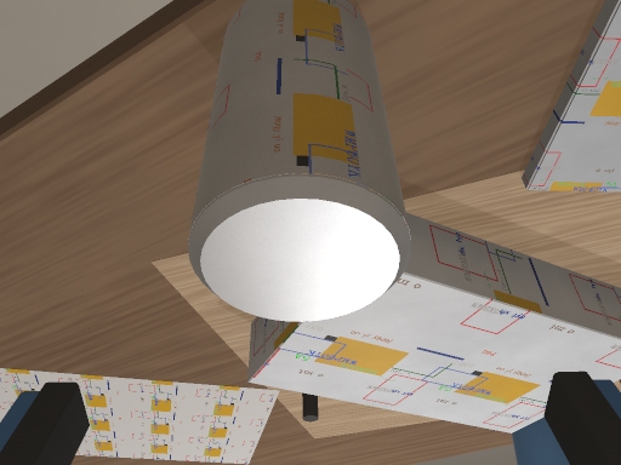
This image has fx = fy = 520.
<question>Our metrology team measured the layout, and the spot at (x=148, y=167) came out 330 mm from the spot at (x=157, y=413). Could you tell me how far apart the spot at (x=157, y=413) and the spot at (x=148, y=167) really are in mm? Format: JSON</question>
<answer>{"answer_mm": 330}</answer>
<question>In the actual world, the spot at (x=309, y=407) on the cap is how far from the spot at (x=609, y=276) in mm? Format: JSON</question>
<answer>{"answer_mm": 266}</answer>
